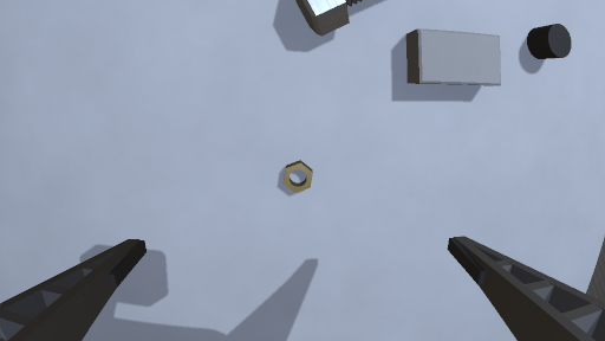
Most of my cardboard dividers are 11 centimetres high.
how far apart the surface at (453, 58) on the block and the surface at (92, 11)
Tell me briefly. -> Roughly 22.5 centimetres in a straight line.
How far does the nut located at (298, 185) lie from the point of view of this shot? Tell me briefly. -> Around 20.7 centimetres.
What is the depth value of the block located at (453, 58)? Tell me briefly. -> The block located at (453, 58) sits about 17.4 centimetres away.
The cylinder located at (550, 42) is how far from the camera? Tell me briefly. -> I'd estimate 17.1 centimetres.
